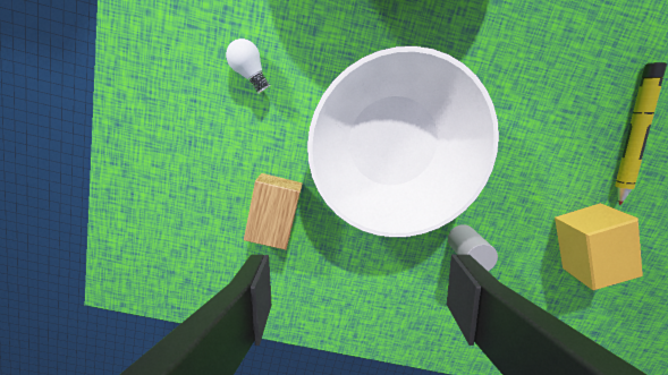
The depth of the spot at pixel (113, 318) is 1335 mm.
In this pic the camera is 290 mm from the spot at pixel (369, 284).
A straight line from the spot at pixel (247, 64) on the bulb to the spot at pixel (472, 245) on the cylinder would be 202 mm long.
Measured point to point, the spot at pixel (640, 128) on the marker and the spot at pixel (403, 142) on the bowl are 174 mm apart.
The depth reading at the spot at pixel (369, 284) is 290 mm.
